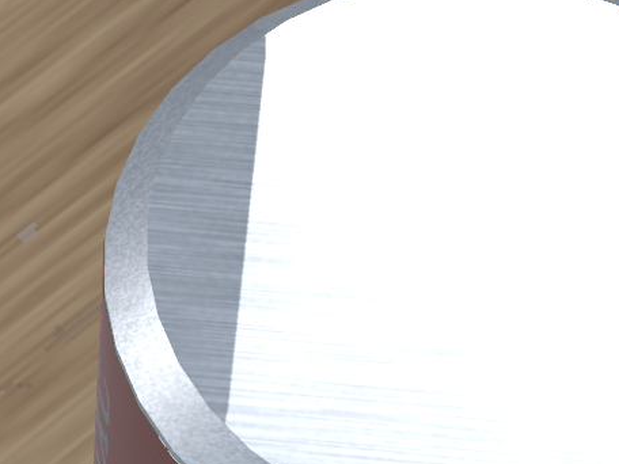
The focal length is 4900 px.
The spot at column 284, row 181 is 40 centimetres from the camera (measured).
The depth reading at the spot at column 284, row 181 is 40 centimetres.
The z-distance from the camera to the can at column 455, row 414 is 39 centimetres.
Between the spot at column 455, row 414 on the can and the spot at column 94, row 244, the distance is 12 centimetres.
